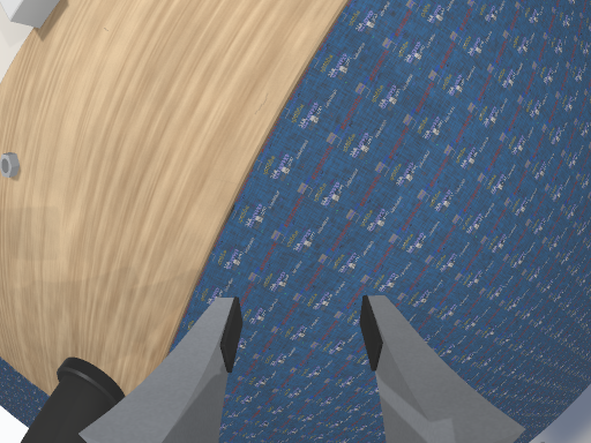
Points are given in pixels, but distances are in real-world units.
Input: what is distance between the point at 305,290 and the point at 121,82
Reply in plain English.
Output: Around 996 mm, point to point.
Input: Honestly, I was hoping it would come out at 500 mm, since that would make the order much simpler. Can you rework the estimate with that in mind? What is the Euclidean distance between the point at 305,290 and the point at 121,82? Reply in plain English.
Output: It comes to 996 mm.
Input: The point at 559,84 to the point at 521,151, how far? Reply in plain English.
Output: 415 mm
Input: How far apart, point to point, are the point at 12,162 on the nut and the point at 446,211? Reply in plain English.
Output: Roughly 1140 mm in a straight line.
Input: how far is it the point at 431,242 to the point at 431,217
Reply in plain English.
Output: It's about 103 mm.
